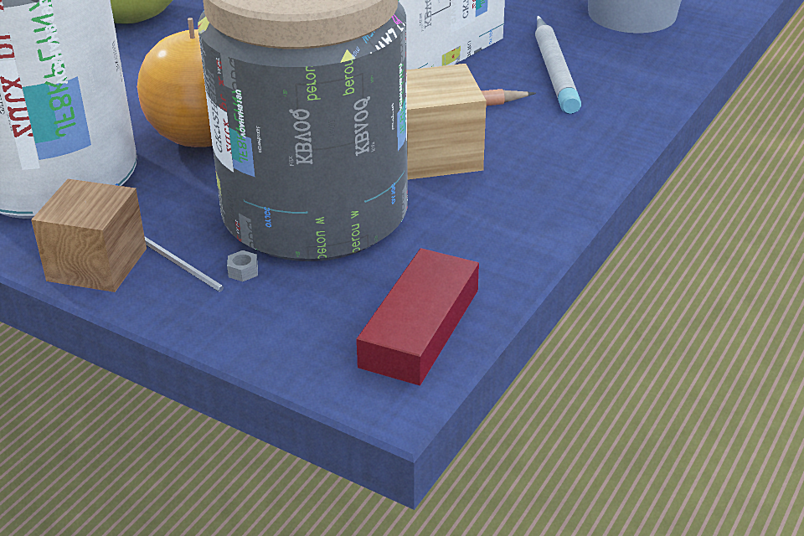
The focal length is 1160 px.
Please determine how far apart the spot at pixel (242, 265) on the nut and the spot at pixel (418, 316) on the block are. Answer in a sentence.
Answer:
My estimate is 91 mm.
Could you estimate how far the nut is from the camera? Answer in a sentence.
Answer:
That's 512 mm.
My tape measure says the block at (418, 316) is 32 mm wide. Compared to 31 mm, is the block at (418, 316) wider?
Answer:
Yes
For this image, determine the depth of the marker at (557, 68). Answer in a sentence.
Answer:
It's 670 mm away.
